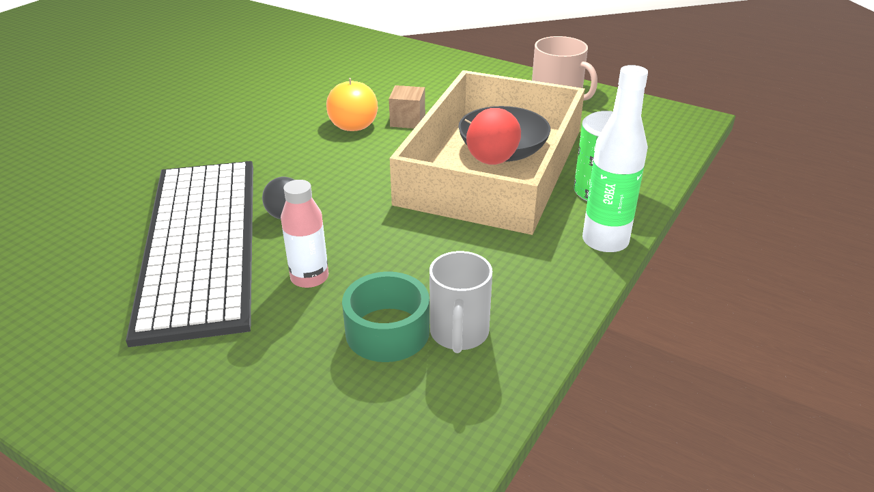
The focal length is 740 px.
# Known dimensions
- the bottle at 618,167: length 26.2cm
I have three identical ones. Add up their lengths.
That comes to 78.6cm.
